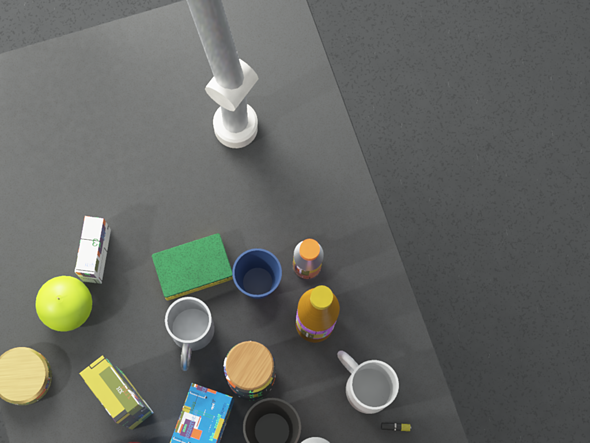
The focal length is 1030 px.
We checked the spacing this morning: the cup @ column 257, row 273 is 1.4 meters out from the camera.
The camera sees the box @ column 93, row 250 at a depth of 1.3 meters.
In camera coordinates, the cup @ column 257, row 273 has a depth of 1.4 meters.
